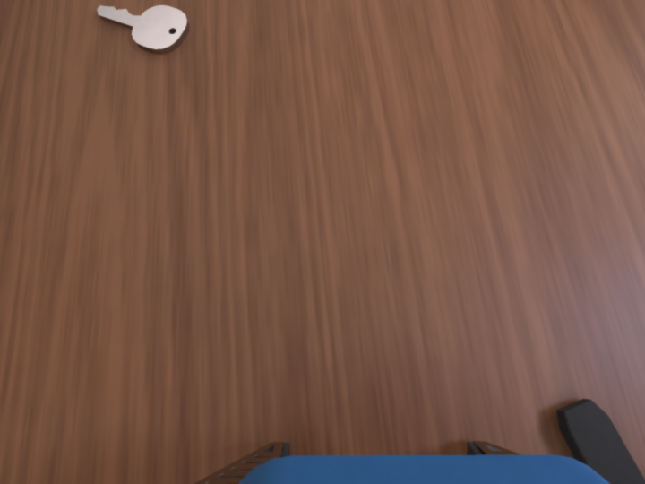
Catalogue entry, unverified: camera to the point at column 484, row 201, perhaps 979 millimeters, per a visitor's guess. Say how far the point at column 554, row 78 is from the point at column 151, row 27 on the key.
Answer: roughly 198 millimeters
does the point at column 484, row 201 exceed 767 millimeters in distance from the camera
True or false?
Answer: false
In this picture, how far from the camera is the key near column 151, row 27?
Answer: roughly 201 millimeters
